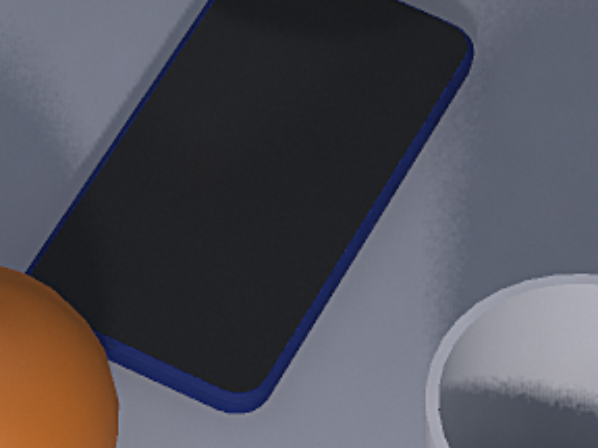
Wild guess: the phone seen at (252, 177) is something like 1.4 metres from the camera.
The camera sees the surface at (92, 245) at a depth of 1.3 metres.
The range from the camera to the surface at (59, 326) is 1.2 metres.
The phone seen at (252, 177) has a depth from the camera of 1.3 metres.
